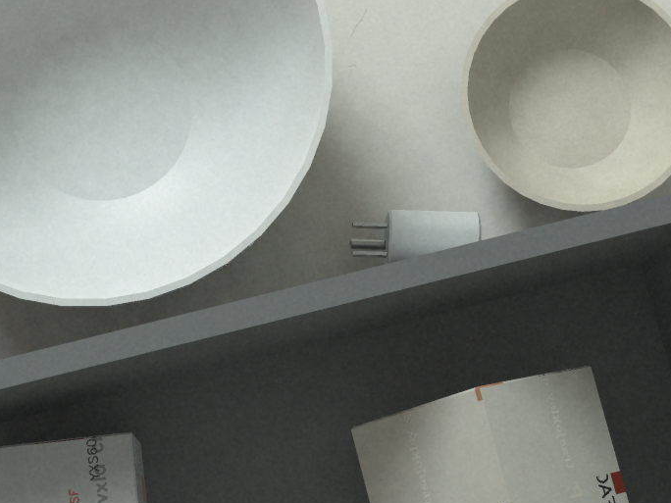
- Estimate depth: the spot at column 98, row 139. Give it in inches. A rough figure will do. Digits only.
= 32
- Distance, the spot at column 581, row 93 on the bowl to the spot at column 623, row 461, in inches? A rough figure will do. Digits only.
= 7
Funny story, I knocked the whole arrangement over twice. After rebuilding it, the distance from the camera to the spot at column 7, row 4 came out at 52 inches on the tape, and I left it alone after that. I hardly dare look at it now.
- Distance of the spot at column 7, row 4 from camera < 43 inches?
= no
